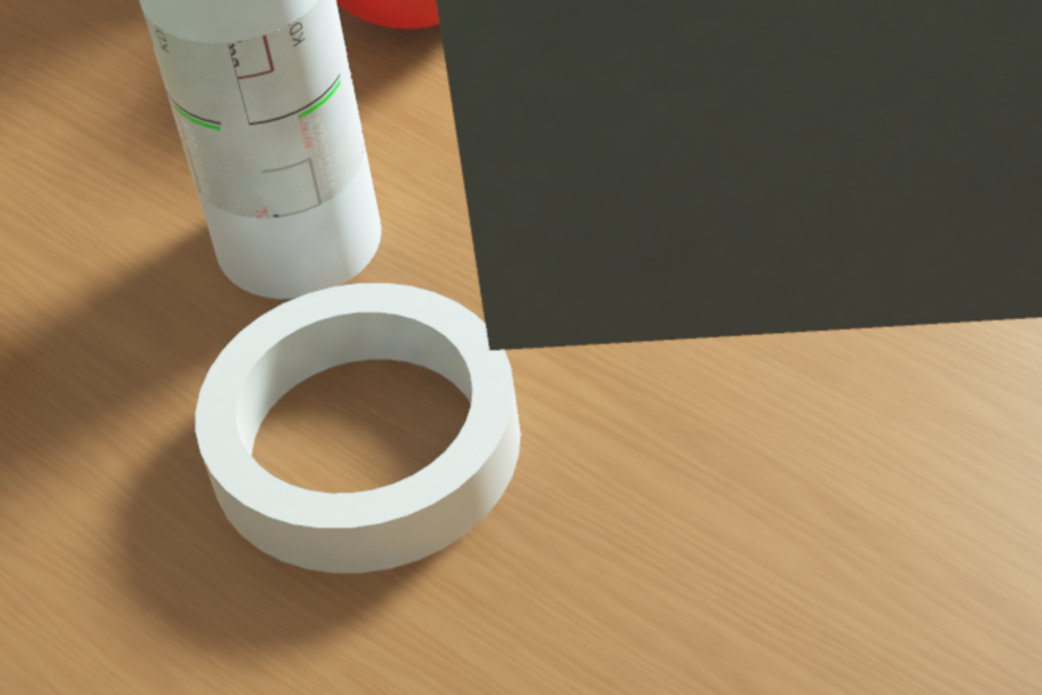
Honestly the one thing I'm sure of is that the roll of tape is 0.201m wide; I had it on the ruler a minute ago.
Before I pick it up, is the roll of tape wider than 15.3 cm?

Yes

